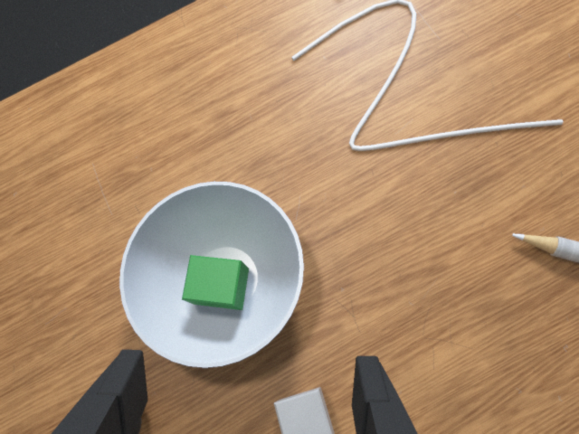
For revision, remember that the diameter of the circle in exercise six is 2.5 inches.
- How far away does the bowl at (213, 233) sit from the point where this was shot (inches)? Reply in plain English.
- The distance between the lens and the bowl at (213, 233) is 16.7 inches.
